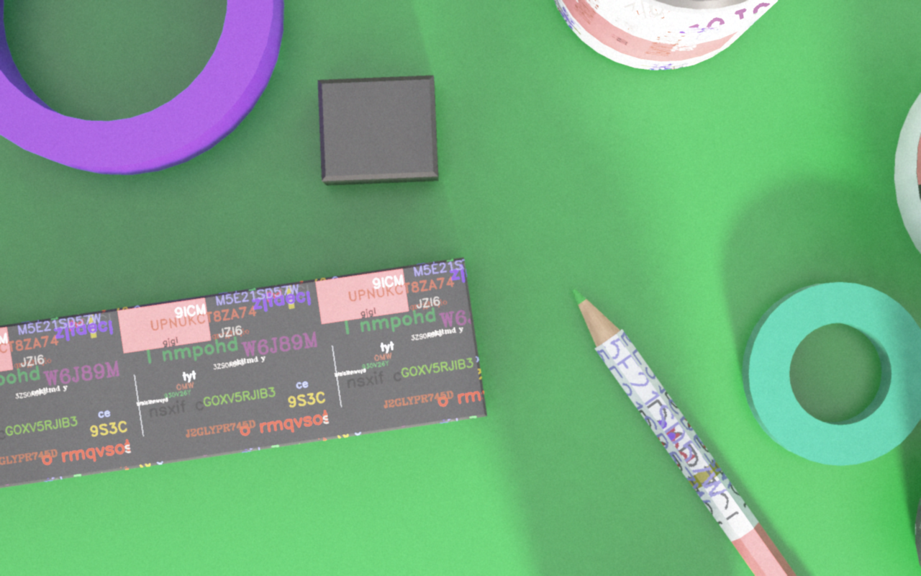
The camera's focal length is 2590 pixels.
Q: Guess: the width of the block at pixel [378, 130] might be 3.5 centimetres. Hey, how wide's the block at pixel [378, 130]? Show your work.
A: Depth ≈ 79.4 cm
Edge pixels: (319, 132), (436, 128)
Apparent size = √((436 − 319)² + (132 − 128)²) = 117 px
Physical size = depth × apparent size ÷ focal length = 79.4 × 117 ÷ 2590 = 3.6 cm
